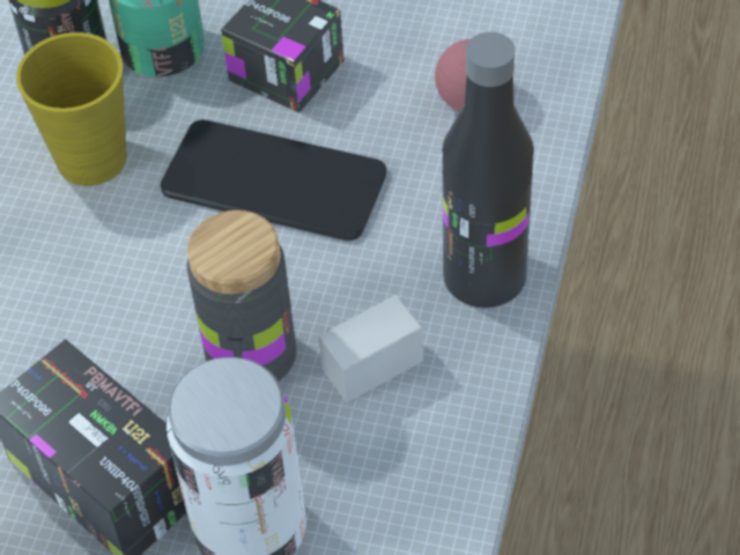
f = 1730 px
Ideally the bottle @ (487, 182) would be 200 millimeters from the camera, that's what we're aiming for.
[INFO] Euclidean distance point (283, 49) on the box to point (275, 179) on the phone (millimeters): 99
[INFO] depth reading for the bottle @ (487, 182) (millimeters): 1112
